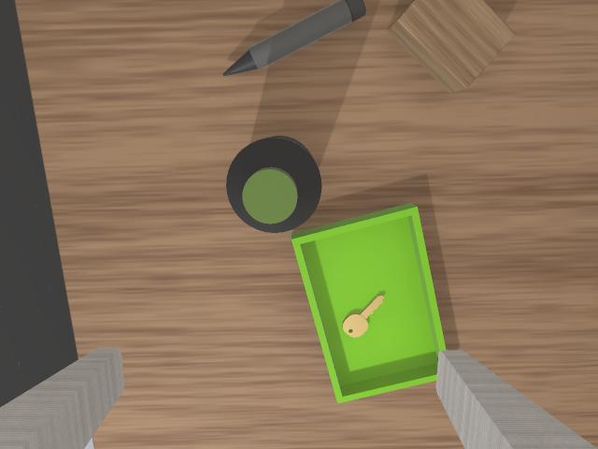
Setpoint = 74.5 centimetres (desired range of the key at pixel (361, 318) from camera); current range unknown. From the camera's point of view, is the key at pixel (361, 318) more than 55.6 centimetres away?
No.
